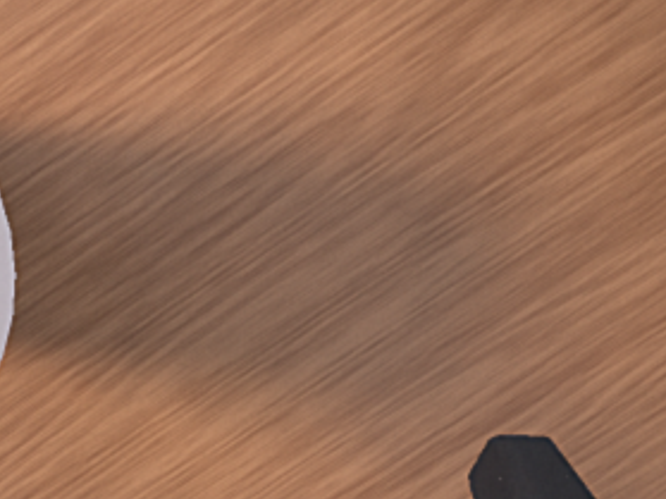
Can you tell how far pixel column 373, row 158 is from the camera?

About 22.7 centimetres

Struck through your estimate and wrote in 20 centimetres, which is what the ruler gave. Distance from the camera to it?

20 centimetres

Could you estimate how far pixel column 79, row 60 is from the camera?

About 17.8 centimetres

